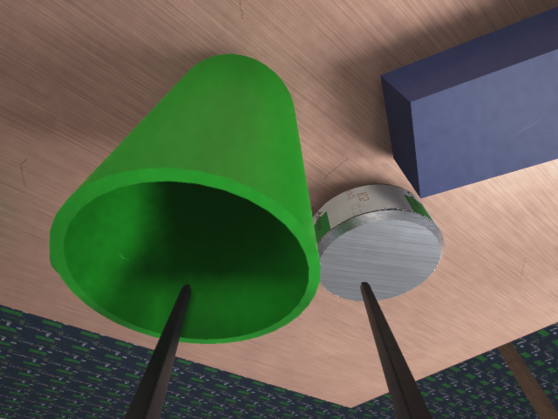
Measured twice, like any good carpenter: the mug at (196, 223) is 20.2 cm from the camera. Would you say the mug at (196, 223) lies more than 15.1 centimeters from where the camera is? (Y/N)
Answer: Y
